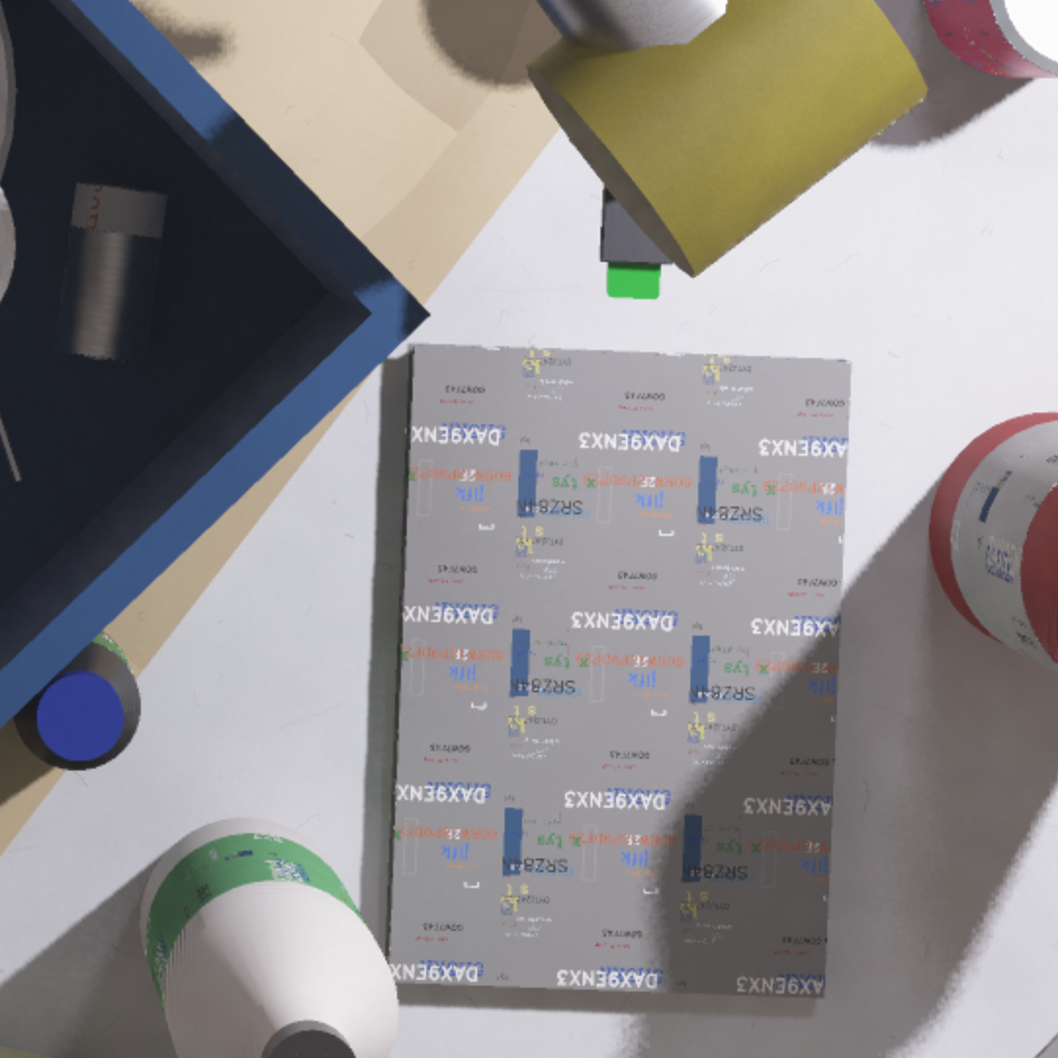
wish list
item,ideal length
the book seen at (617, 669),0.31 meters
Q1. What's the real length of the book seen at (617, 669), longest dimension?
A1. My estimate is 0.23 meters.

